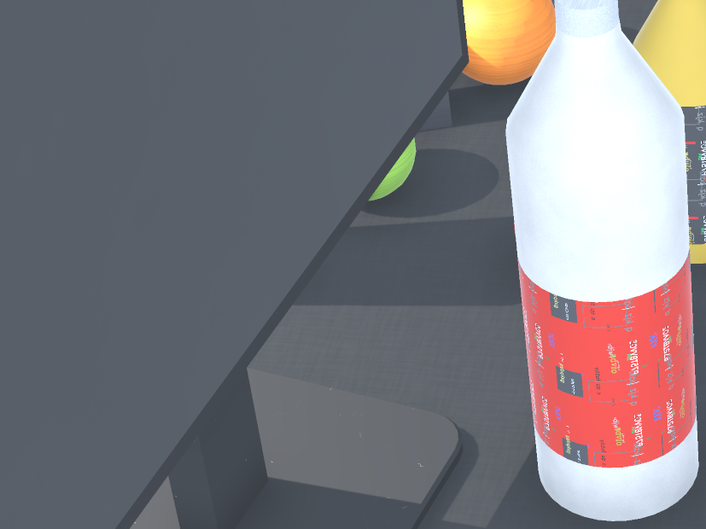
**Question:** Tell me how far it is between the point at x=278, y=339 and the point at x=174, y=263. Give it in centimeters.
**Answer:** 28.6 cm.

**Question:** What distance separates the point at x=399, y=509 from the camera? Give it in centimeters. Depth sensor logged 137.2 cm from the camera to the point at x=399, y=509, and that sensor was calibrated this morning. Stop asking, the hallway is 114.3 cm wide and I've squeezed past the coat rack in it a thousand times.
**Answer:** 137.2 cm.

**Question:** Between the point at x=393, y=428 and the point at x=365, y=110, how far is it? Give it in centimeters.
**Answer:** 18 cm.

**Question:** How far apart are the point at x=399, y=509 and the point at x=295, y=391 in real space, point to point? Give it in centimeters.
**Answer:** 11.9 cm.

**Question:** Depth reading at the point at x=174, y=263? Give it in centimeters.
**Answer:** 123.1 cm.

